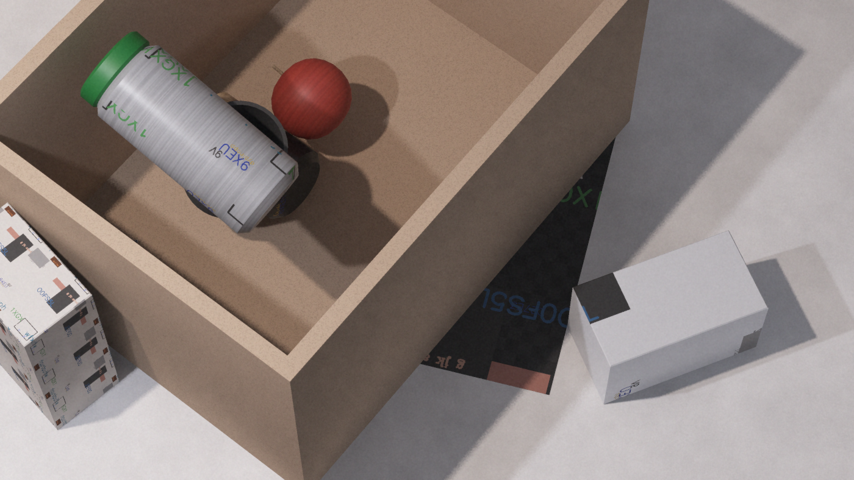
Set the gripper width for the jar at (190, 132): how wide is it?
0.06 metres.

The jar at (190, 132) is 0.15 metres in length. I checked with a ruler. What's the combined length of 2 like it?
0.3 metres.

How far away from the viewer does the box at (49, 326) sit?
1.54 metres.

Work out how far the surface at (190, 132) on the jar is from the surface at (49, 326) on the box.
0.16 metres.

